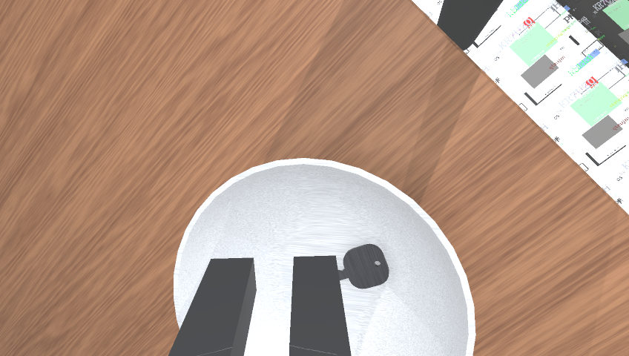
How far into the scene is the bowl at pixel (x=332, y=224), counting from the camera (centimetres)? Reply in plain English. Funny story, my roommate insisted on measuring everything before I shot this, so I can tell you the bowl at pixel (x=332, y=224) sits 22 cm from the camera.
I'll go with the given 22 centimeters.
